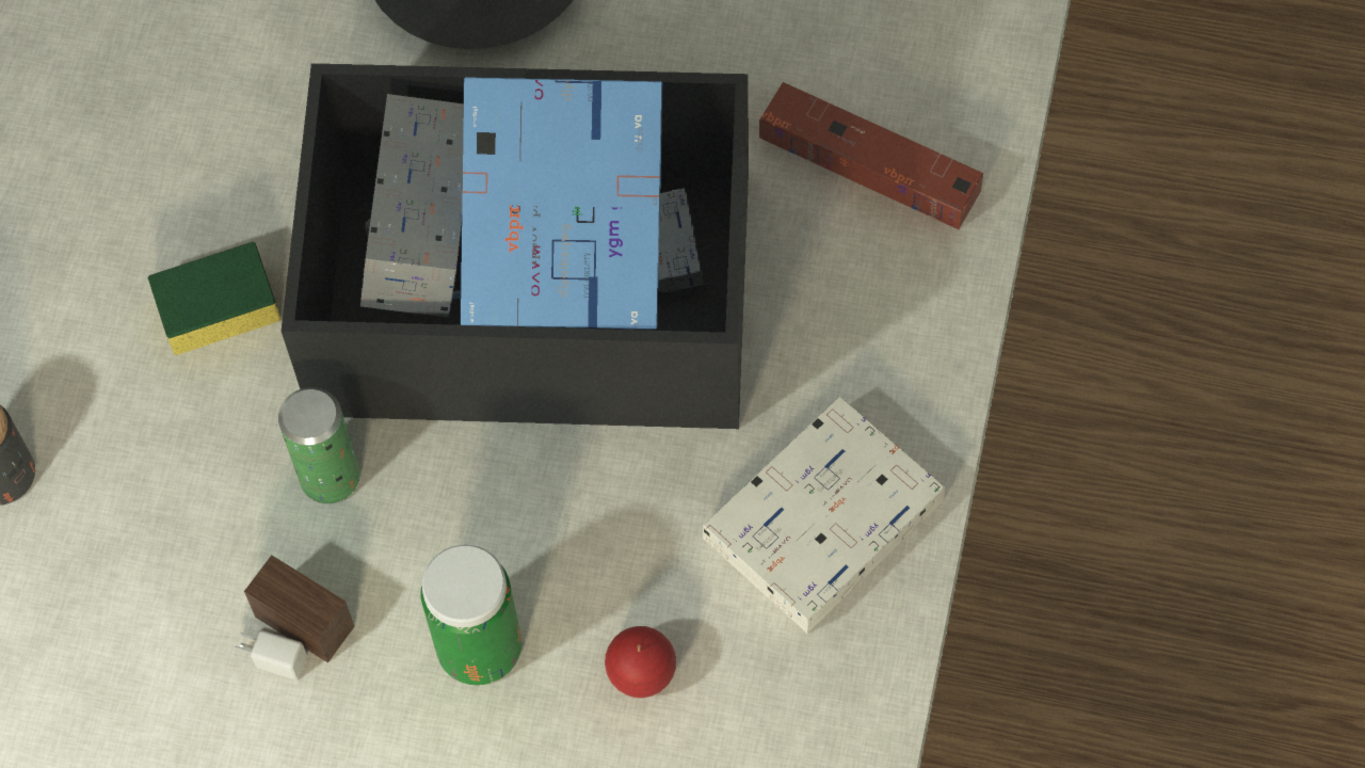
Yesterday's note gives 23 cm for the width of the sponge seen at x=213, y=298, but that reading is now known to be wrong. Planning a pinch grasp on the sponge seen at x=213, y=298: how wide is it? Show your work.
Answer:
Depth ≈ 261.2 cm
Endpoints: (160, 316), (268, 280)
Size in pixels = √((268 - 160)² + (316 - 280)²) = 114 px
Focal length ≈ 2950 px
Actual size = depth × size in pixels / focal length = 261.2 × 114 / 2950 = 10.1 cm
